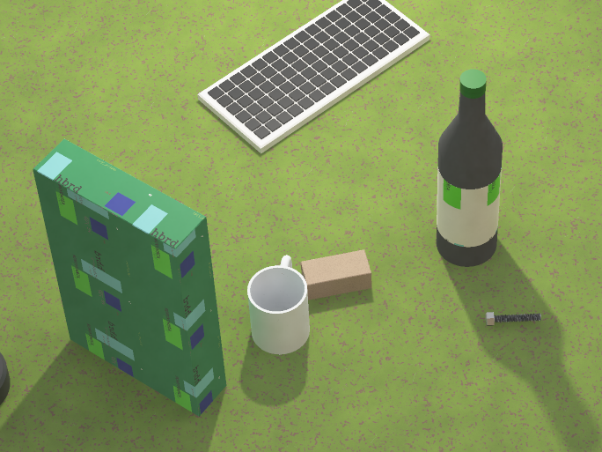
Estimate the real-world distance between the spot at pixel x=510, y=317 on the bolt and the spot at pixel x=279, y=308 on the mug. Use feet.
From the spot at pixel x=510, y=317 on the bolt to the spot at pixel x=279, y=308 on the mug it is 0.9 ft.
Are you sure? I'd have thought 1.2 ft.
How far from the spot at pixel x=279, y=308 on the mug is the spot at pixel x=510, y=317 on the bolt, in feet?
In the real scene, the spot at pixel x=510, y=317 on the bolt and the spot at pixel x=279, y=308 on the mug are separated by 0.9 ft, point to point.
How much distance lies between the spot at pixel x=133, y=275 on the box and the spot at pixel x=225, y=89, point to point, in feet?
As the crow flies, the spot at pixel x=133, y=275 on the box to the spot at pixel x=225, y=89 is 1.7 ft.
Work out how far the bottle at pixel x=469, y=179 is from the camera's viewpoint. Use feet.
The bottle at pixel x=469, y=179 has a depth from the camera of 7.7 ft.
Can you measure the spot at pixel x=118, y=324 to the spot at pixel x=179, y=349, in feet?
The spot at pixel x=118, y=324 and the spot at pixel x=179, y=349 are 0.3 ft apart.
